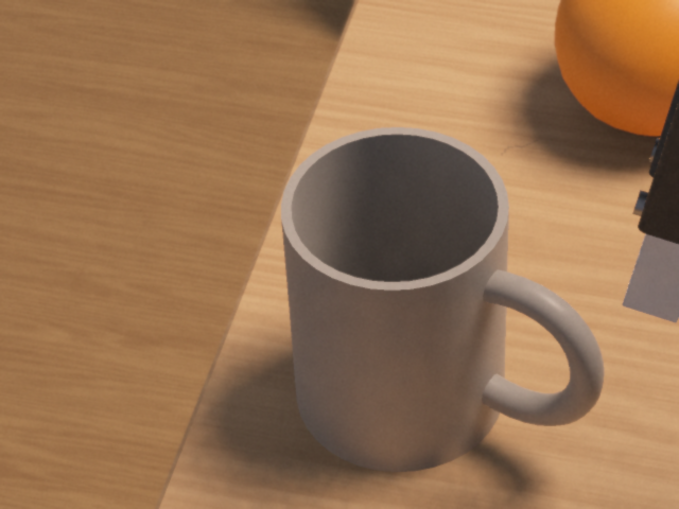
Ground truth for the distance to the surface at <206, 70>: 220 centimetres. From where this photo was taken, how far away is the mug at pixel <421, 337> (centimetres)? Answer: 62.9 centimetres
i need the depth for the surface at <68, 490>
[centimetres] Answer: 184.2 centimetres
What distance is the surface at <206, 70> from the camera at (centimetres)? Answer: 220 centimetres
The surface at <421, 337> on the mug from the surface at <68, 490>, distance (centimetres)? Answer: 125.2 centimetres
